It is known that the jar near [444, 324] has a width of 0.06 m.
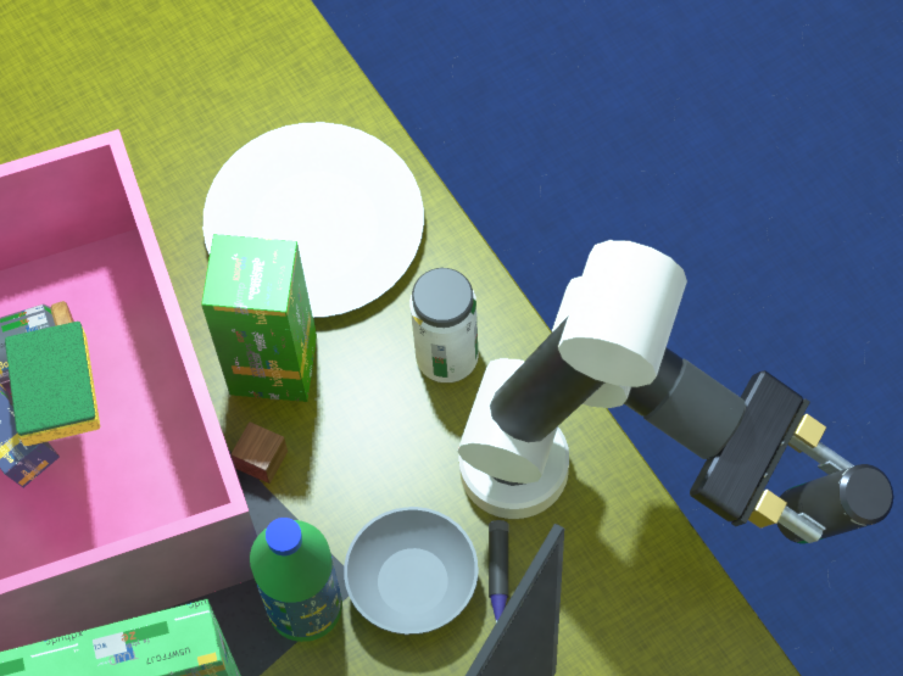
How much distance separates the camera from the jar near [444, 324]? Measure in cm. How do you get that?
Real size ~ 6.0 cm, as given
Endpoints: (412, 327), (476, 323)
Size in the image = sqrt((476 - 412)**2 + (327 - 323)**2) = 64 px
Focal length ~ 2170 px
Distance from the camera = focal length * real size / size in the image = 2170 * 6.0 / 64 = 203.4 cm
